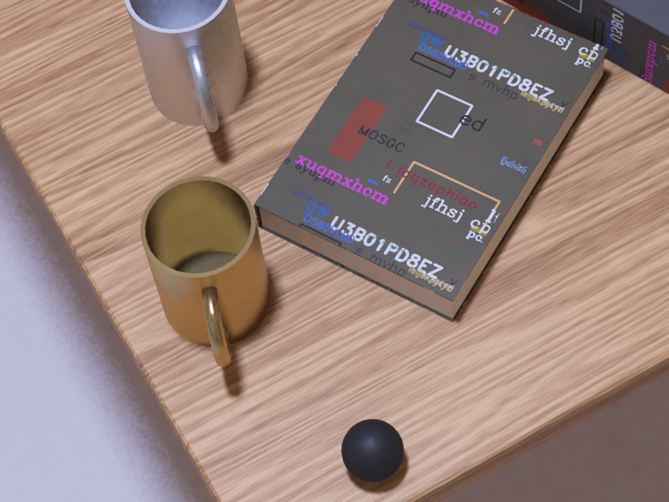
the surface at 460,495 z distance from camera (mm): 1890
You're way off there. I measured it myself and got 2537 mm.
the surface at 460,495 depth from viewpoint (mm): 2537
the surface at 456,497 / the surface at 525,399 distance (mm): 900
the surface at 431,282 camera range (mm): 1671
